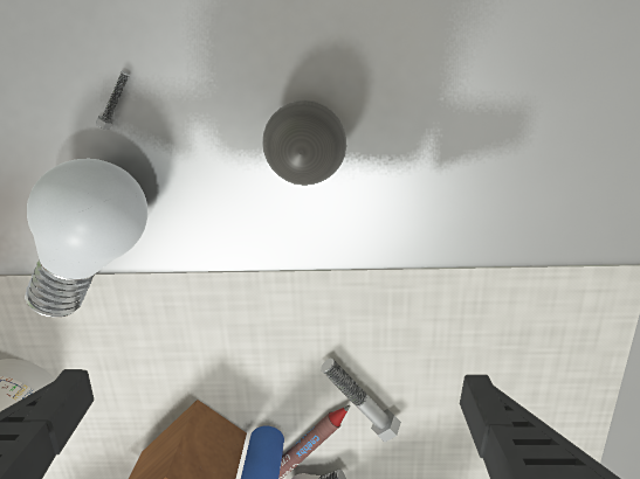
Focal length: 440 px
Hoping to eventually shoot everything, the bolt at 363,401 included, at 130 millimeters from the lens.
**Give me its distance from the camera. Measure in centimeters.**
26.4 cm.

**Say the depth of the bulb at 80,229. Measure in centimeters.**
18.6 cm.

